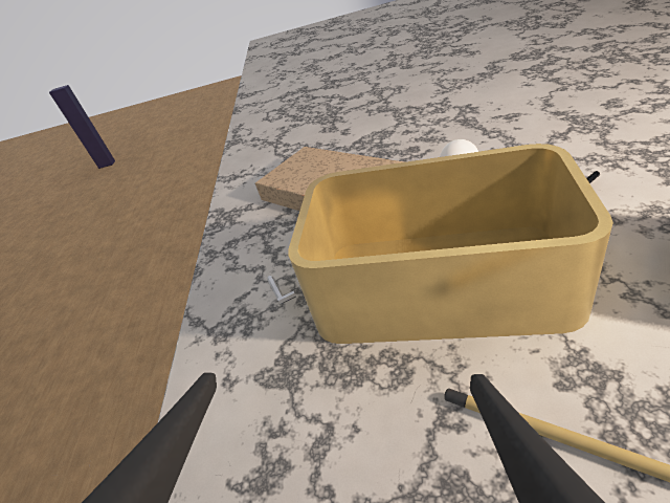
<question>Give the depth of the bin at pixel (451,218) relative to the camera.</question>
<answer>I'd say 35.7 cm.</answer>
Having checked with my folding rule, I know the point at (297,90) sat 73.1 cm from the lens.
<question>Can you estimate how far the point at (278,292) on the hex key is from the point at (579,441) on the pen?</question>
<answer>I get 21.8 cm.</answer>
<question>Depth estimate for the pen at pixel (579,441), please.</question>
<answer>The depth is 20.1 cm.</answer>
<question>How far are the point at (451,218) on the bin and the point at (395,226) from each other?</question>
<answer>I get 4.6 cm.</answer>
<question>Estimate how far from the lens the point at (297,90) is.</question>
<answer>Depth: 73.1 cm.</answer>
